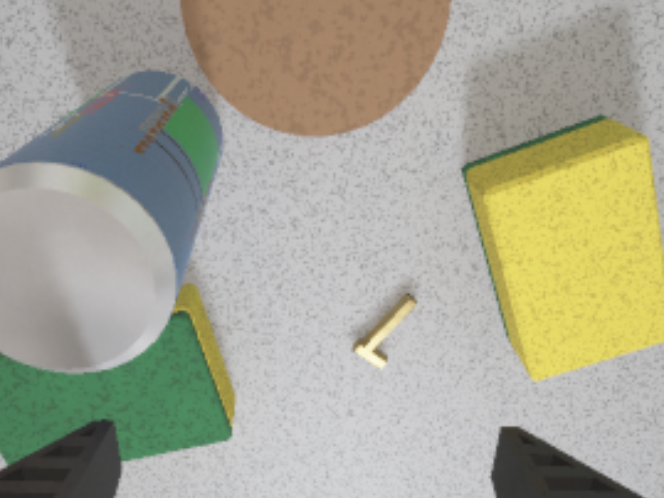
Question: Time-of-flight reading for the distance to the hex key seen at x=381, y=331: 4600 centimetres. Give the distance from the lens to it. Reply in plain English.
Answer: About 29.5 centimetres, going by the photo. Is 4600 centimetres a typo?

